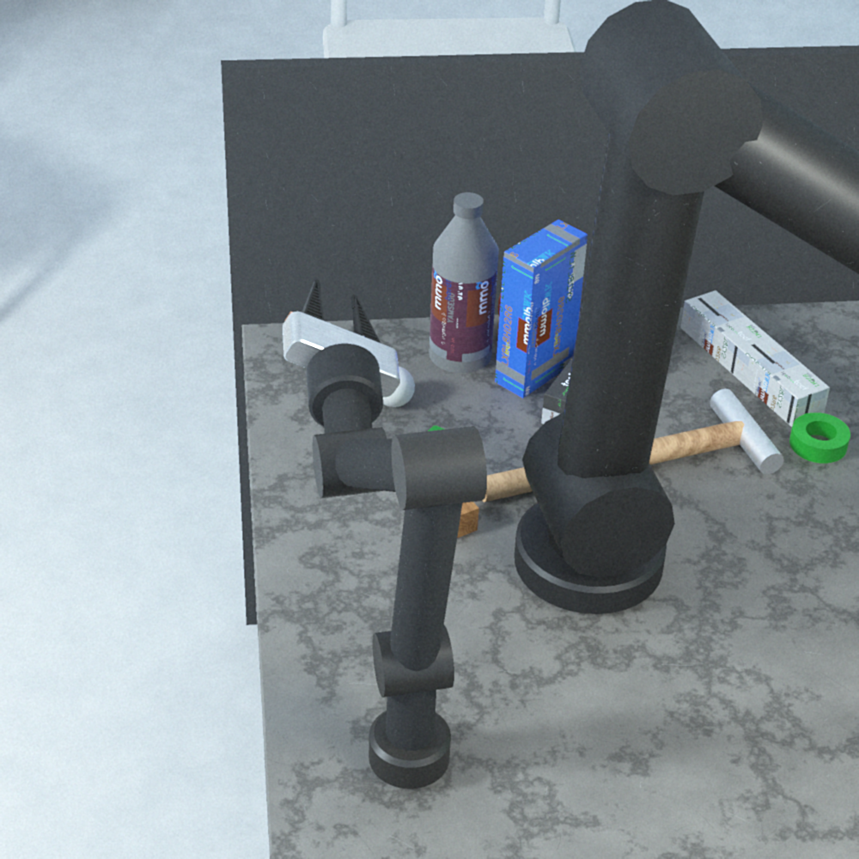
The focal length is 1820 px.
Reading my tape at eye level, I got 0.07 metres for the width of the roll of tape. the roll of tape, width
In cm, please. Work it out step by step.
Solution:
True size ≈ 7.0 cm (as stated)
There's nothing to calculate: the width is 7.0 cm.
